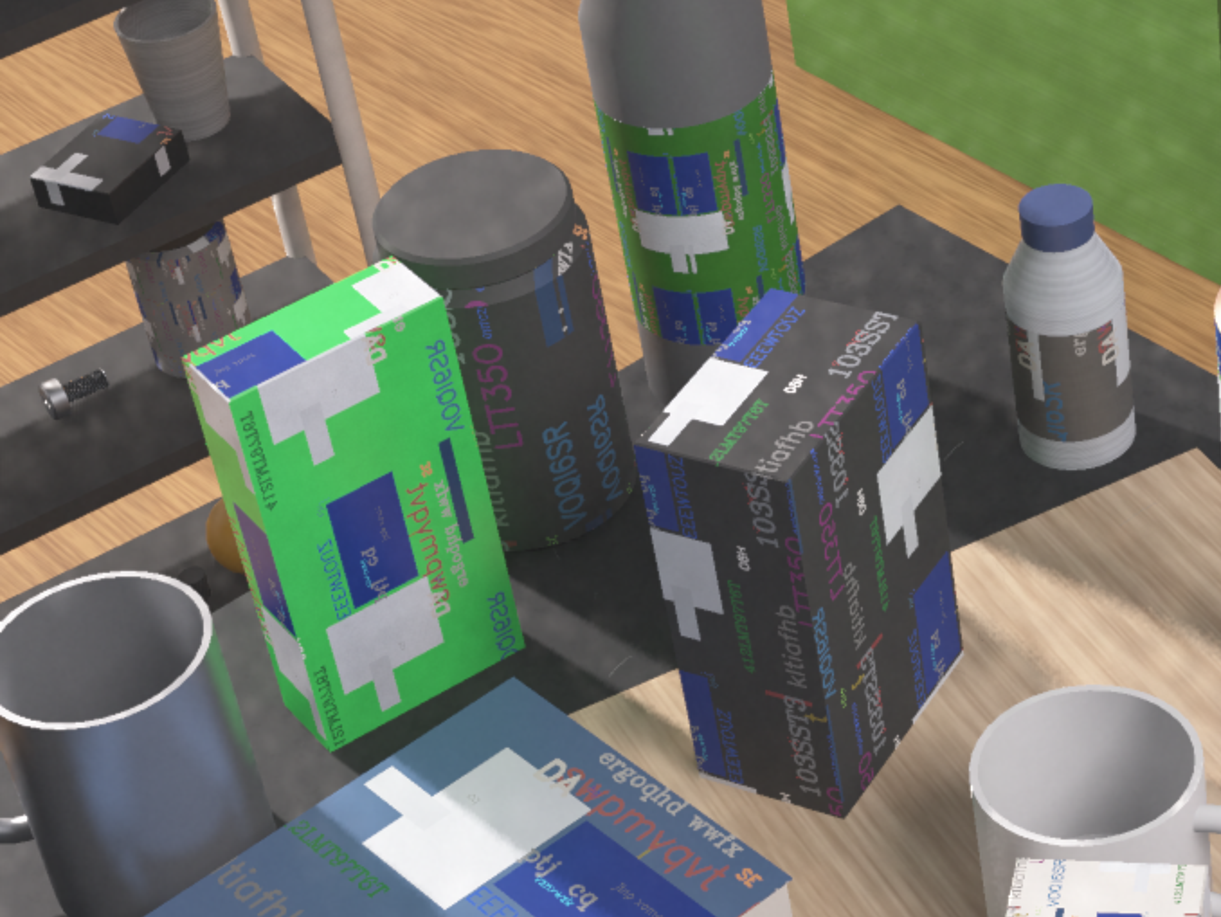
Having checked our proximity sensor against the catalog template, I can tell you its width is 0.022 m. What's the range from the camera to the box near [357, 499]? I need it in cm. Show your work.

True span ≈ 9.8 cm
Edges: (235, 541), (481, 468)
Span in pixels = √((481 - 235)² + (541 - 468)²) = 257 px
Focal length ≈ 3490 px
Depth = focal length · true span / span in pixels = 3490 · 9.8 / 257 = 133.1 cm
